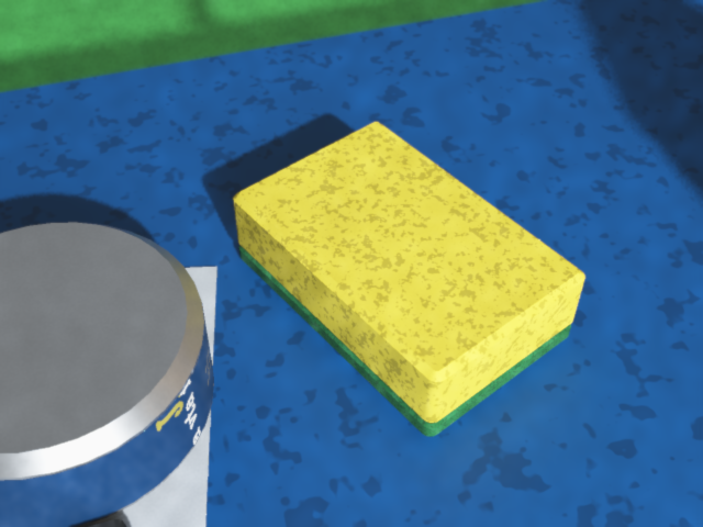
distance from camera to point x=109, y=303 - 24.6 cm
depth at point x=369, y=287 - 26.1 cm
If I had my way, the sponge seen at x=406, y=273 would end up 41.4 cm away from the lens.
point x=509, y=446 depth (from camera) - 25.9 cm
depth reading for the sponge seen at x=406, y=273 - 26.5 cm
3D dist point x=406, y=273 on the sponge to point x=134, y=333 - 7.8 cm
